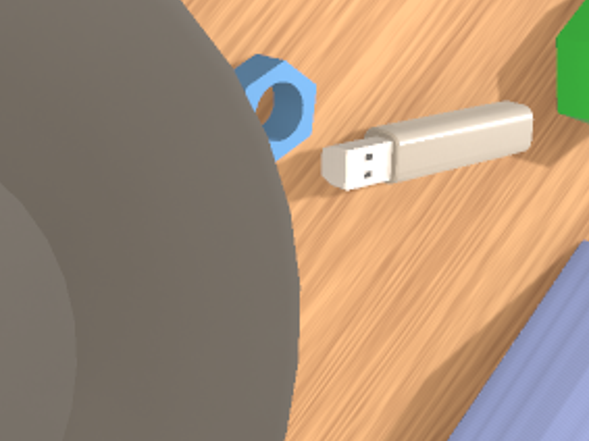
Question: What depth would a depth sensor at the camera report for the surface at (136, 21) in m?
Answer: 0.146 m

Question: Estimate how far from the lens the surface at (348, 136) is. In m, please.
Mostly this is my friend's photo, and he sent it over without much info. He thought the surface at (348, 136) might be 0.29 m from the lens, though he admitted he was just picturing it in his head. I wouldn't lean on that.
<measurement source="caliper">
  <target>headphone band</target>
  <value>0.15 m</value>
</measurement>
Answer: 0.206 m

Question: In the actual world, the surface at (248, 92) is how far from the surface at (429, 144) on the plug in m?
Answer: 0.047 m

